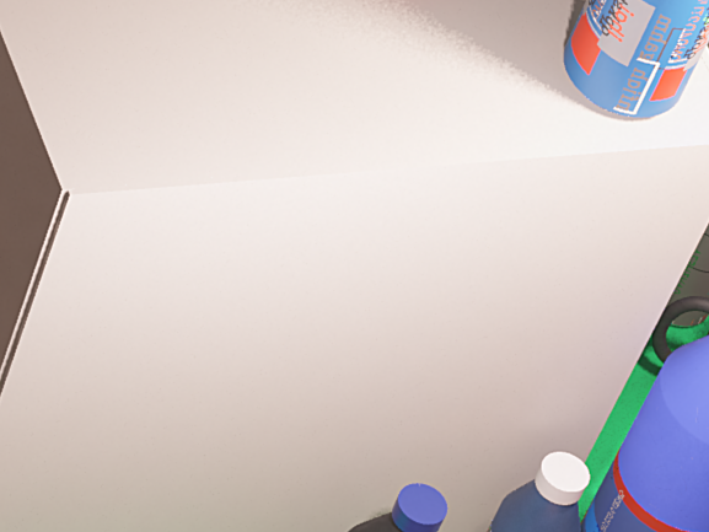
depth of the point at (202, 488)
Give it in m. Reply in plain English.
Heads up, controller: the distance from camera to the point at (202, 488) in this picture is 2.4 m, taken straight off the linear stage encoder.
2.4 m from the camera.

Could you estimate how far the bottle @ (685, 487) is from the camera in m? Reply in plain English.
Depth: 2.45 m.

